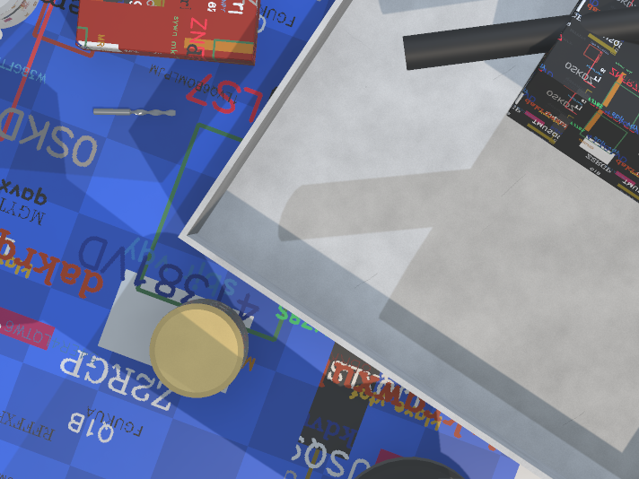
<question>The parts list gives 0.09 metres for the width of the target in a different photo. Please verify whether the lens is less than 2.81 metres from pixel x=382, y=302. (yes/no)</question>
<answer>Yes.</answer>
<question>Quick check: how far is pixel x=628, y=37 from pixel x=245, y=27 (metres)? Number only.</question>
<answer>0.27</answer>
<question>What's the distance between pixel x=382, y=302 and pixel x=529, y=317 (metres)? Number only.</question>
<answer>0.11</answer>
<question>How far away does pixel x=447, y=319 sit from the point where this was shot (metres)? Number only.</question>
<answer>2.31</answer>
